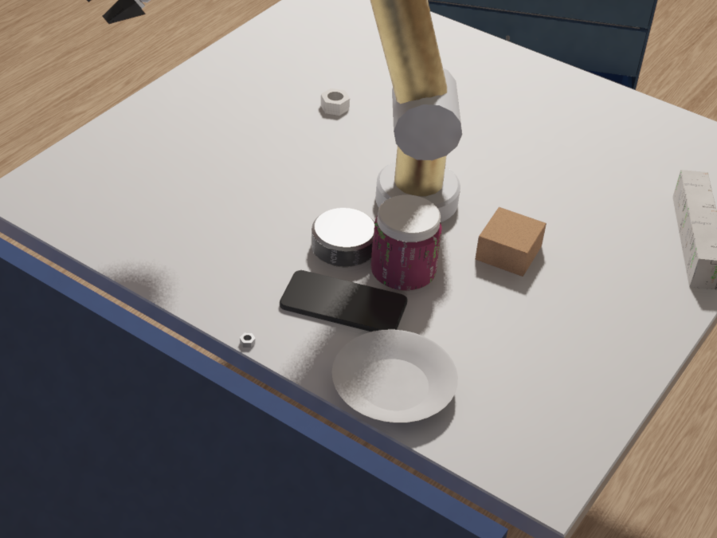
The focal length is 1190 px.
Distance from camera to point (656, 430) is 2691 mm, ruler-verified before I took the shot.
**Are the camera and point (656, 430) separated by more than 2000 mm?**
yes

